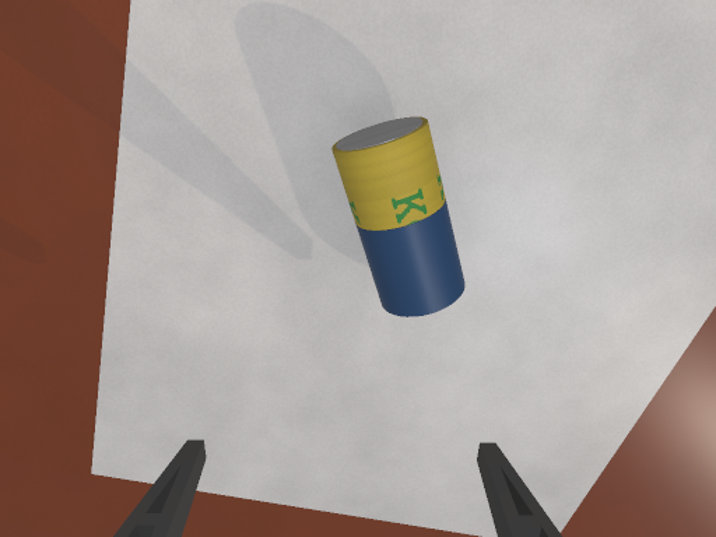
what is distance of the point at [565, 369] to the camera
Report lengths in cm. 18.5
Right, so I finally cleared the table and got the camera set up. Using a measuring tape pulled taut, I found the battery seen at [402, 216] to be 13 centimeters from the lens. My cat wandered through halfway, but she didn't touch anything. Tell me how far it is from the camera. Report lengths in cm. 13
